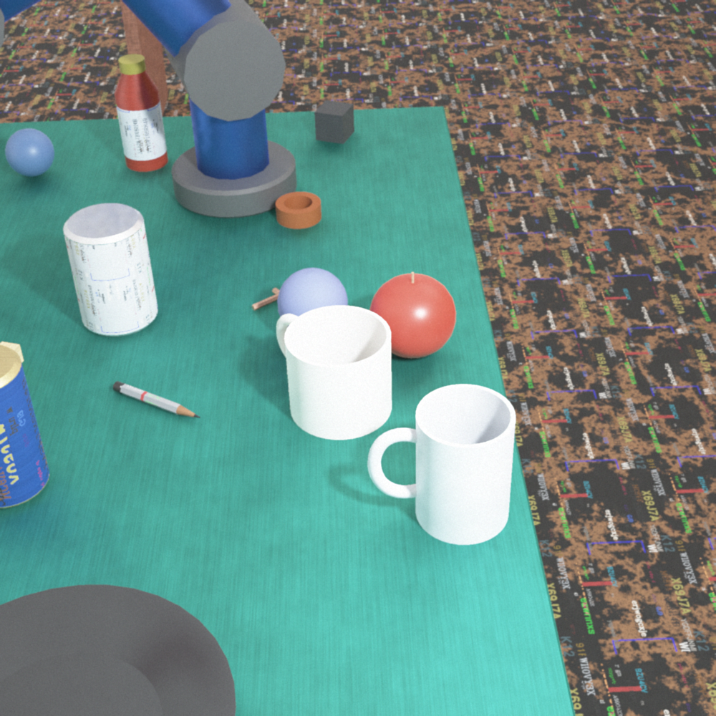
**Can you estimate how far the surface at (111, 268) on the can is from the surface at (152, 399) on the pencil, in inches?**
5.3 inches

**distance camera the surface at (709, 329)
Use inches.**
100.1 inches

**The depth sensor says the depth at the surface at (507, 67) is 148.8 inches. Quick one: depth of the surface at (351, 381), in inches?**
36.5 inches

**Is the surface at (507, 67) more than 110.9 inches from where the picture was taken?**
Yes

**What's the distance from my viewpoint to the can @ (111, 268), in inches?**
41.1 inches

